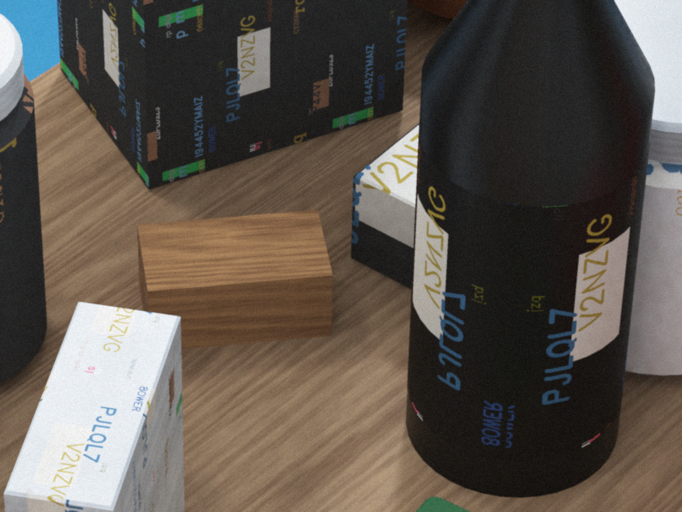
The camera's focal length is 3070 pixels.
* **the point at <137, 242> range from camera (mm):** 980
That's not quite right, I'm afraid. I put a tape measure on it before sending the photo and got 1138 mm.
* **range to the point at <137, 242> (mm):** 1138
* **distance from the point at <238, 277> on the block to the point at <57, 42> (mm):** 1763
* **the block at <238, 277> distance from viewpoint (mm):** 1080
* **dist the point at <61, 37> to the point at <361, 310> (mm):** 181
